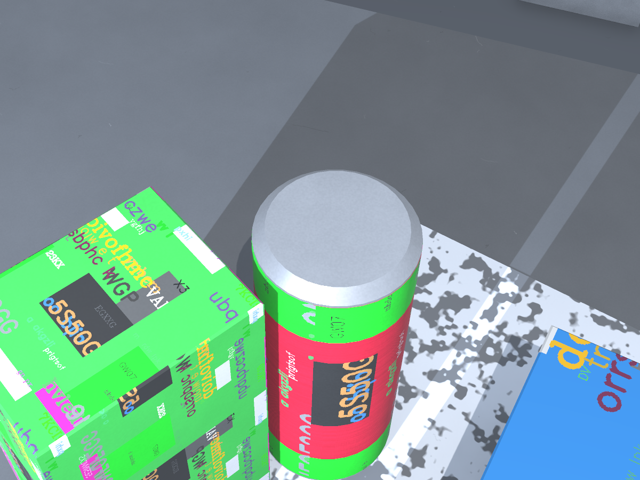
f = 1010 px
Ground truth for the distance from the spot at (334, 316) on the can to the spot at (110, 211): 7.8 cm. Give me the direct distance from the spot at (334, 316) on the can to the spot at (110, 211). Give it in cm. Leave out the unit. 7.8
